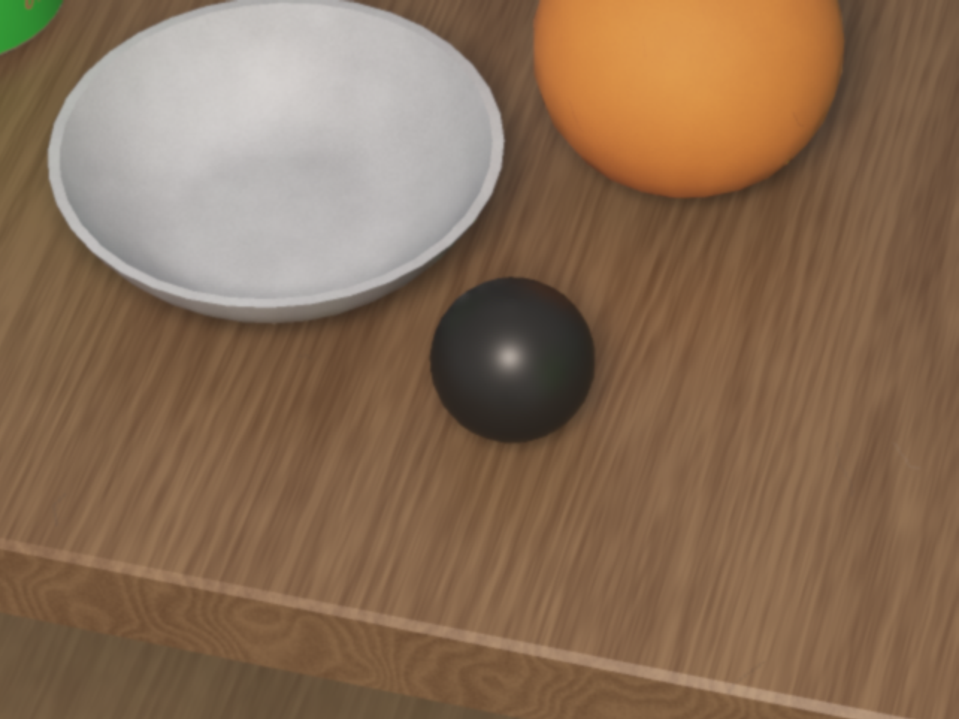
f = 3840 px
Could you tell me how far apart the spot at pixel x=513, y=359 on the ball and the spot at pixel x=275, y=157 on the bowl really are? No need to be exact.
0.13 meters
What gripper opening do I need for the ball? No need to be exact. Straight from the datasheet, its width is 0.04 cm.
I think there's been a mix-up: it looks like 0.04 meters, not 0.04 cm.
